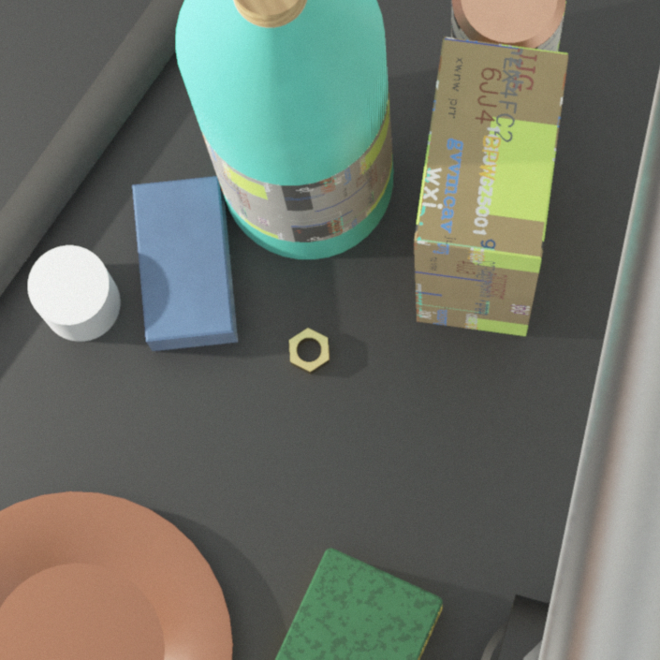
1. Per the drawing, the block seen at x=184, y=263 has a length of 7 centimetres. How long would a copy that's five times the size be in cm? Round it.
That comes to 35 centimetres.
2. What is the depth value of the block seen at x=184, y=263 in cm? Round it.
The depth is 102 centimetres.
